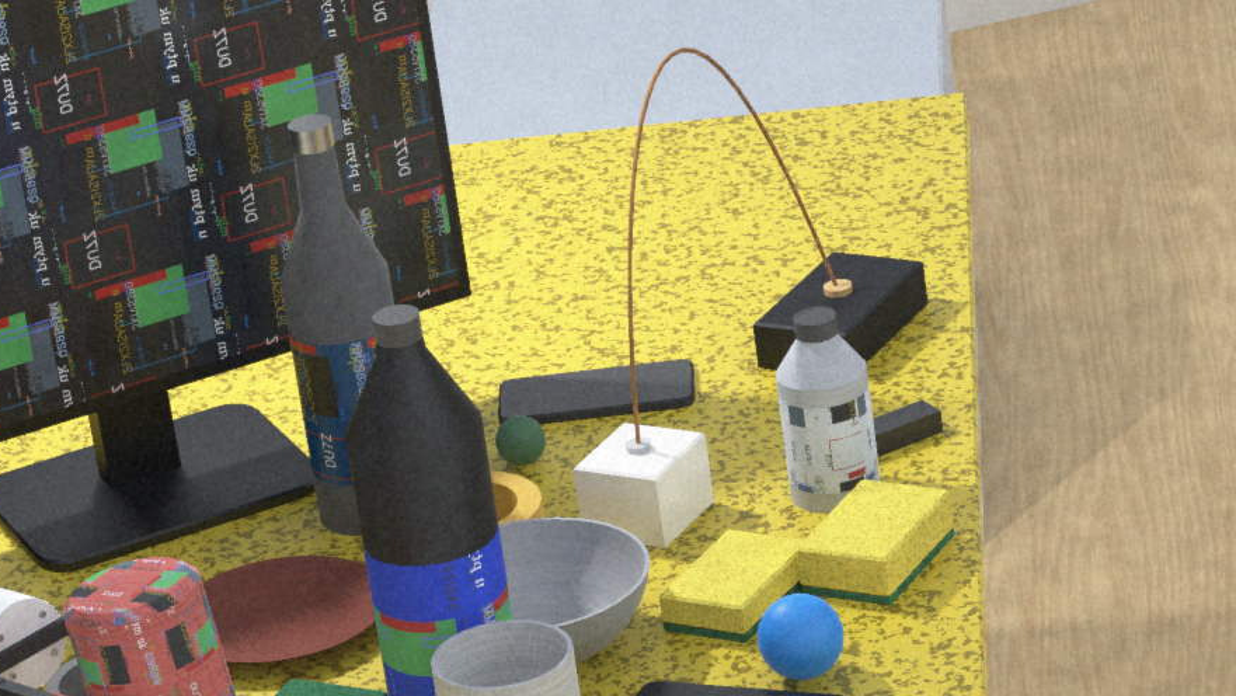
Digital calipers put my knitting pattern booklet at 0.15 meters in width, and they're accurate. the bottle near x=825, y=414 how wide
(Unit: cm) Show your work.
Distance ≈ 392.0 cm
Opposite edges: (780, 415), (870, 403)
Span in the image = sqrt((870 - 780)^2 + (415 - 403)^2) = 91 px
Focal length ≈ 5690 px
True span = distance * span in the image / focal length = 392.0 * 91 / 5690 = 6.3 cm
